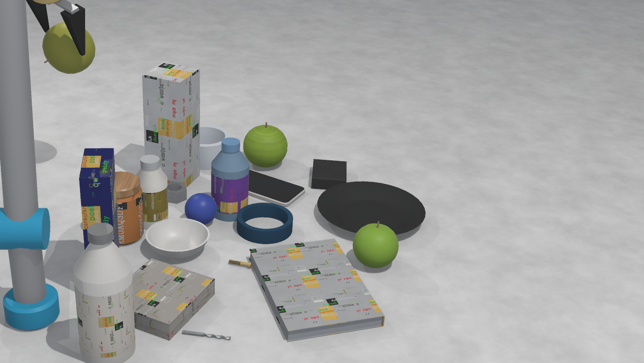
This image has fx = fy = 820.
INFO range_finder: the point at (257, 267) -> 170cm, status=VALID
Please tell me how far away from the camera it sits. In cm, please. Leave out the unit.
170
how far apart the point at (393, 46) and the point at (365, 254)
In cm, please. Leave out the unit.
151.8
